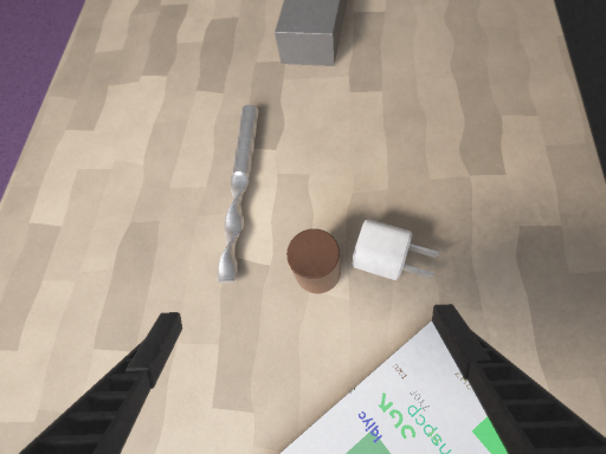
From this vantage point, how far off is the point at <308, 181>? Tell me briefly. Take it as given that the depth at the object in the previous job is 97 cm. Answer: 24.8 cm.
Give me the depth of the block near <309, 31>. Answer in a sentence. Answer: The camera is 26.2 cm from the block near <309, 31>.
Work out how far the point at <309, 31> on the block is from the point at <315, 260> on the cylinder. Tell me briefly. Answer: 17.1 cm
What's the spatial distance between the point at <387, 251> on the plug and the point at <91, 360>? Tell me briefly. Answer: About 18.1 cm.
